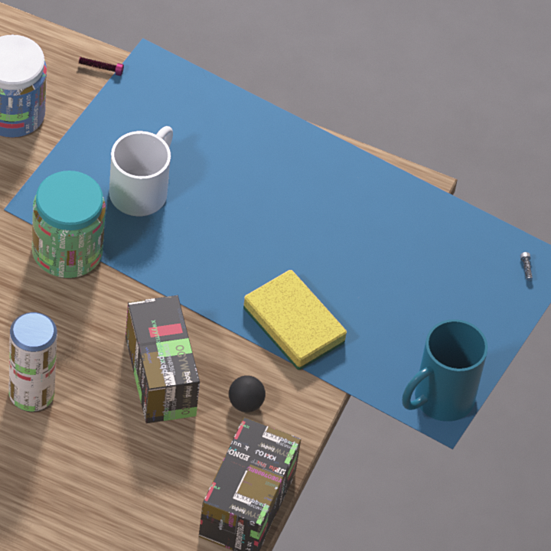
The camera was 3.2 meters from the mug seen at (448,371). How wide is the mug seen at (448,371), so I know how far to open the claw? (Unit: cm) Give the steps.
Depth = 320.0 cm (given)
Edge pixels: (421, 360), (480, 380)
Apparent size = sqrt((480 - 421)**2 + (380 - 360)**2) = 62 px
Focal length ~ 3090 px
Actual size = depth * apparent size / focal length = 320.0 * 62 / 3090 = 6.4 cm
